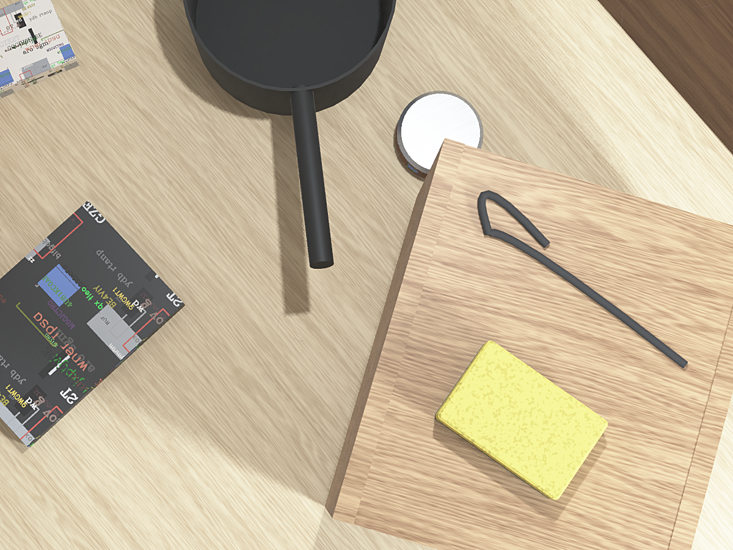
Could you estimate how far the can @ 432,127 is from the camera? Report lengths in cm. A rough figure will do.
150 centimetres
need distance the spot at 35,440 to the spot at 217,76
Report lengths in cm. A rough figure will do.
39 centimetres
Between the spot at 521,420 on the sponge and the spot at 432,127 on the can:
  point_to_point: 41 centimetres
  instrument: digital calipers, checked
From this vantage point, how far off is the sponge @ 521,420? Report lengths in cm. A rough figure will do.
119 centimetres
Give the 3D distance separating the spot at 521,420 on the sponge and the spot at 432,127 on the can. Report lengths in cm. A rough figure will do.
41 centimetres
